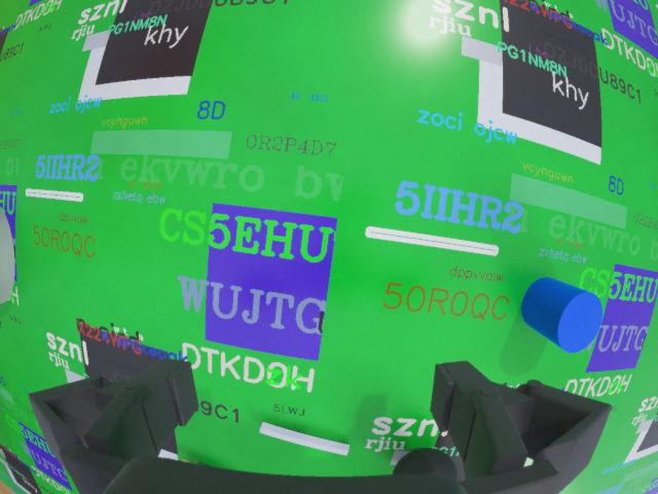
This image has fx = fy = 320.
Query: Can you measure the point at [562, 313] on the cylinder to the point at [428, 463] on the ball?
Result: 0.105 metres
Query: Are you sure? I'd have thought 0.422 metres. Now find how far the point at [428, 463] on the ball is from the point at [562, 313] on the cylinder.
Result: 0.105 metres
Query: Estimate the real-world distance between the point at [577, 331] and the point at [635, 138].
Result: 0.145 metres
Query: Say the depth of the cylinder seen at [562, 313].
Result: 0.119 metres
